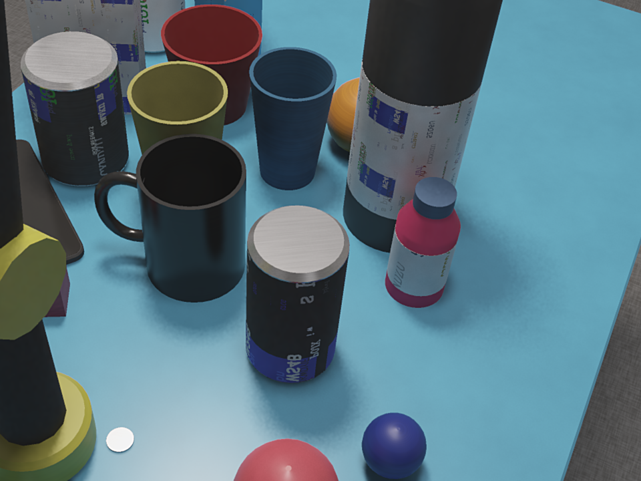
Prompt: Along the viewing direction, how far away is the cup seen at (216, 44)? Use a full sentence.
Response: Relative to the camera, the cup seen at (216, 44) sits at a depth of 83.2 cm.

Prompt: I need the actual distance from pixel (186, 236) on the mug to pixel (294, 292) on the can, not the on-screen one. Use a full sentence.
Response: As the crow flies, pixel (186, 236) on the mug to pixel (294, 292) on the can is 10.9 cm.

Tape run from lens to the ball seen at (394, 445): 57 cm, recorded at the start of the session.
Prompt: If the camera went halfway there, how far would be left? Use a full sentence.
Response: That comes to 28.5 cm.

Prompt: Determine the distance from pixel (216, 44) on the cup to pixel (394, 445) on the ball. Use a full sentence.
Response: From pixel (216, 44) on the cup to pixel (394, 445) on the ball it is 43.4 cm.

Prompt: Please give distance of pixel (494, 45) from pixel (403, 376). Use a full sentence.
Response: As the crow flies, pixel (494, 45) to pixel (403, 376) is 43.6 cm.

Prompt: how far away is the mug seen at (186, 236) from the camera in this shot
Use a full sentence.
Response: Seen from the camera, the mug seen at (186, 236) lies at a depth of 62.9 cm.

